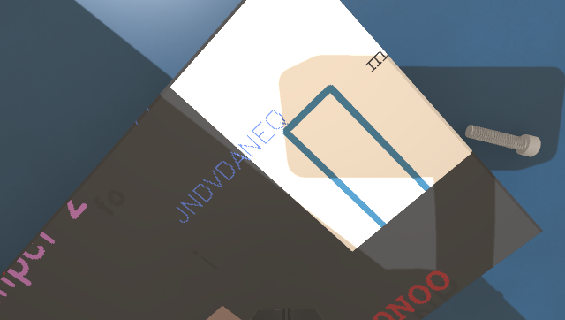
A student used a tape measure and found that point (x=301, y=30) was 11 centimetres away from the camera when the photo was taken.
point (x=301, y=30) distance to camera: 11 centimetres.
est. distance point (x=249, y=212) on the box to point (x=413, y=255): 5.4 centimetres.
